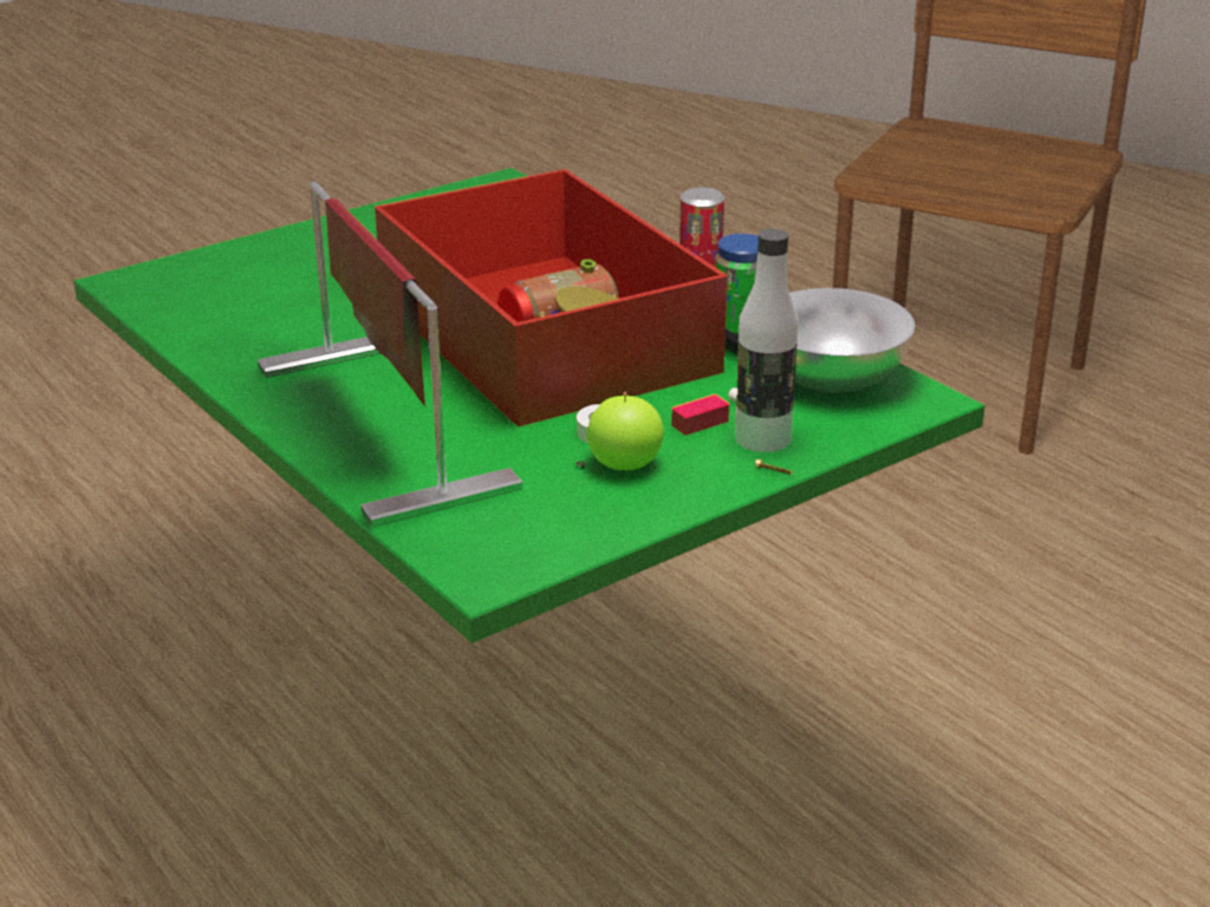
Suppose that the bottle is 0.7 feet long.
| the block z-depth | 5.4 feet |
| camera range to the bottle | 5.1 feet |
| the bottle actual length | 0.7 feet |
